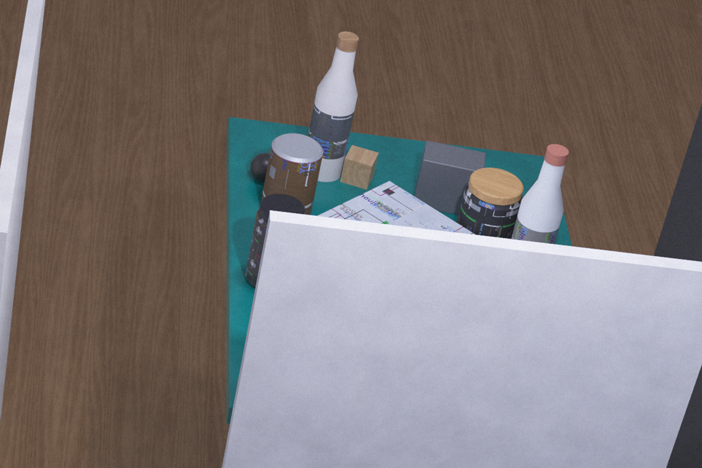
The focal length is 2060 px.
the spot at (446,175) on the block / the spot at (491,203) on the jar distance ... 0.16 m
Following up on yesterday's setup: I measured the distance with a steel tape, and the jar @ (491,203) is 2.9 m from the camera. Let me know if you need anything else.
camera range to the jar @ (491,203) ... 2.9 m
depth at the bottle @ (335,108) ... 3.01 m
